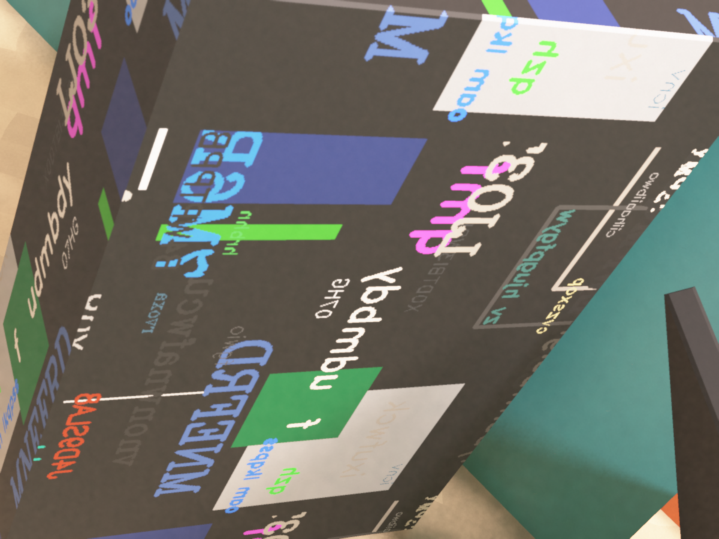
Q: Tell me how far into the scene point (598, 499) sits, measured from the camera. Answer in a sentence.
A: The distance from the camera to point (598, 499) is 44.1 centimetres.
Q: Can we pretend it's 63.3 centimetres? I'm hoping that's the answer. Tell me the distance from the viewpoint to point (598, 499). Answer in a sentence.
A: Along the camera's viewing axis, point (598, 499) is 44.1 centimetres out.
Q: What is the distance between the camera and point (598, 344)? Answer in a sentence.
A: Along the camera's viewing axis, point (598, 344) is 41.5 centimetres out.
